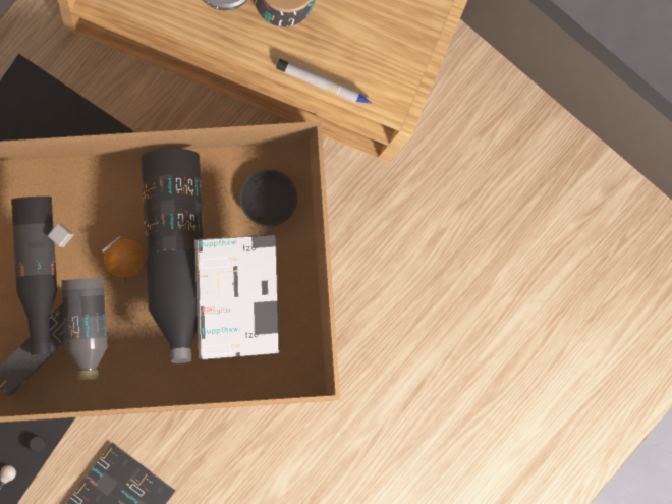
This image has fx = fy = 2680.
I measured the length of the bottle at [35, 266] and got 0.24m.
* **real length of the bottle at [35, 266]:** 0.24m
